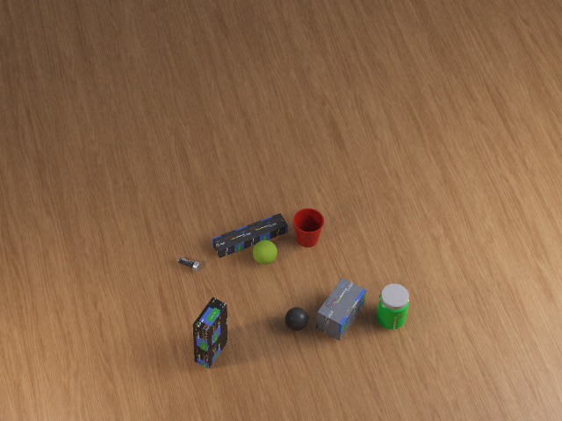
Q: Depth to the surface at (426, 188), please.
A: Around 3.48 meters
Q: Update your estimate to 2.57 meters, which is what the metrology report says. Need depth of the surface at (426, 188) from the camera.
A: 2.57 meters
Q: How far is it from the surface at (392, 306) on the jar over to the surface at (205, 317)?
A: Around 0.33 meters
